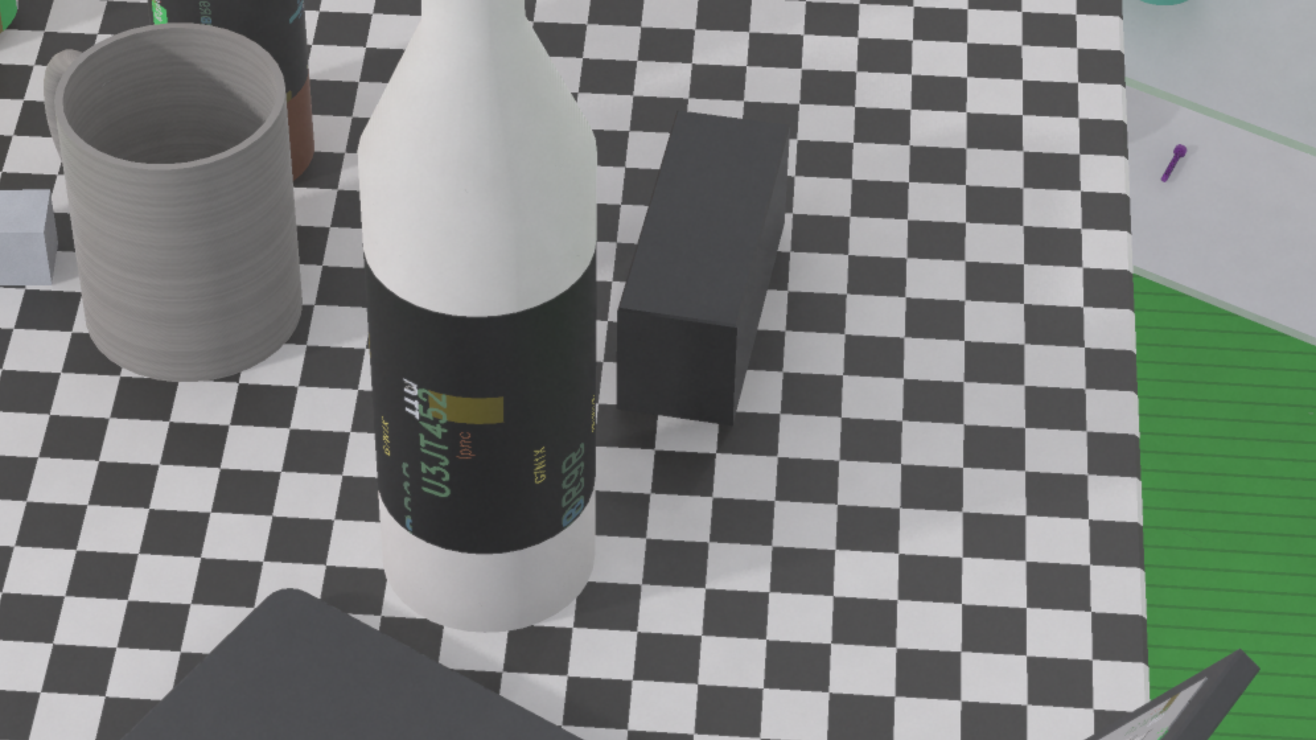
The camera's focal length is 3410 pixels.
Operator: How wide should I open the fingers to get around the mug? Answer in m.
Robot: 0.08
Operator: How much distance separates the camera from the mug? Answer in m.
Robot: 1.22
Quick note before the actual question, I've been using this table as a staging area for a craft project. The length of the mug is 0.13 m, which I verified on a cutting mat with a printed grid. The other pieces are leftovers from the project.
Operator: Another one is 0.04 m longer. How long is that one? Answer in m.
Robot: 0.17
